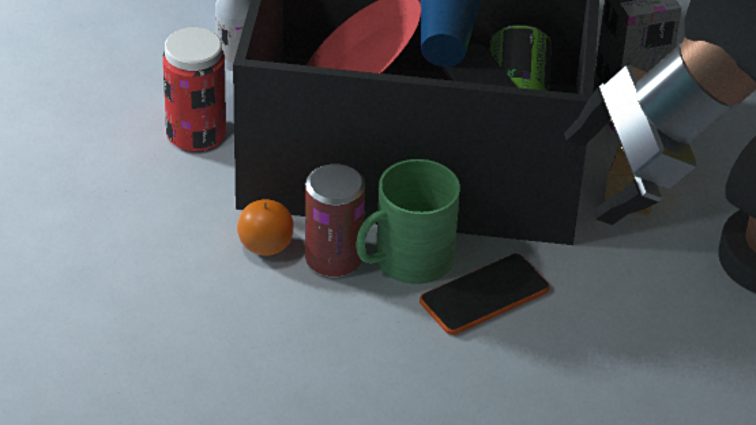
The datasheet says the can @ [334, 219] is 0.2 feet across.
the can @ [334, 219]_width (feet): 0.2
